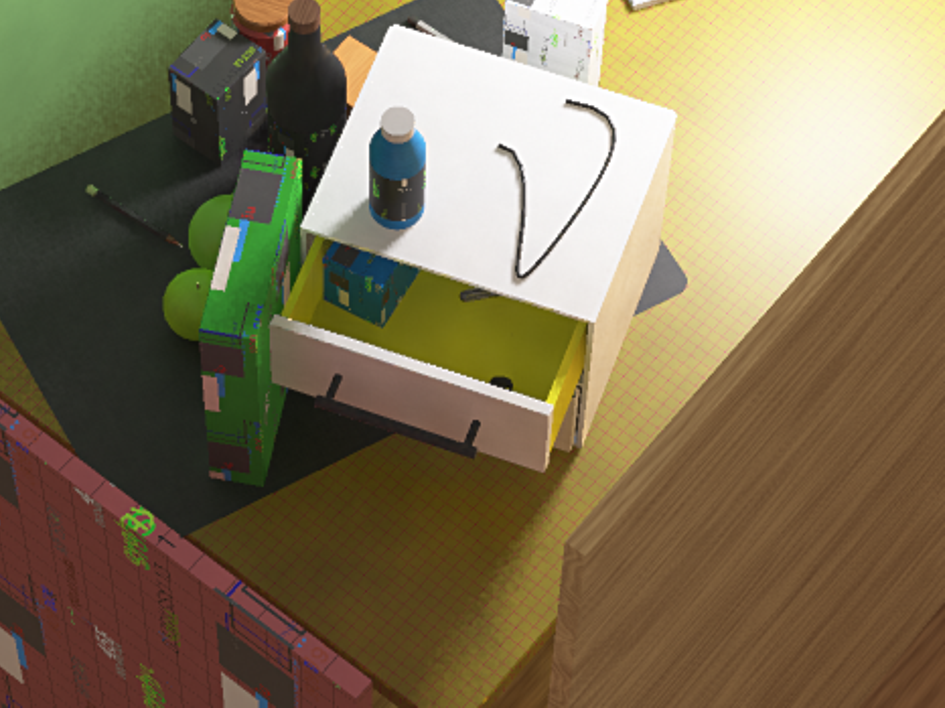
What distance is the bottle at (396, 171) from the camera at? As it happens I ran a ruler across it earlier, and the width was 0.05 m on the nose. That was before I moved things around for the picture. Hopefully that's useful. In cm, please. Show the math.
True size ~ 5.0 cm (from the question)
Endpoints: (370, 167), (424, 167)
Size in the image = 424 - 370 = 54 px
Focal length ~ 3740 px
Depth = focal length * true size / size in the image = 3740 * 5.0 / 54 = 346.3 cm
